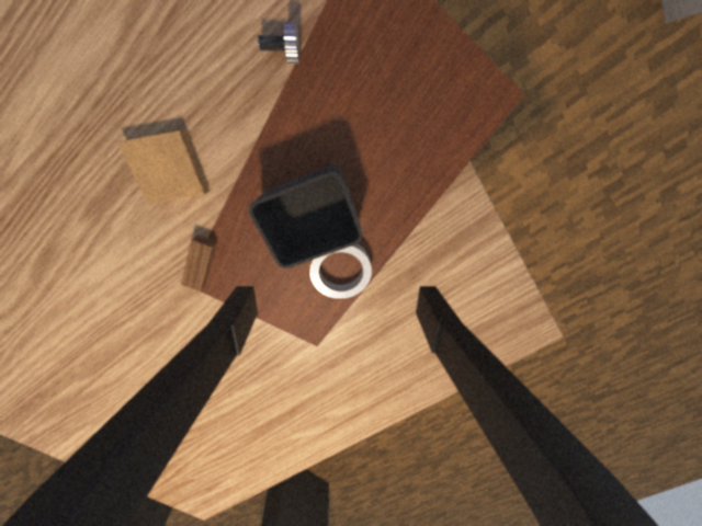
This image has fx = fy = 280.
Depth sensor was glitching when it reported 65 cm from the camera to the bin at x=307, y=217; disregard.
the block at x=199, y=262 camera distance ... 44 cm
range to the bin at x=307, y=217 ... 43.7 cm
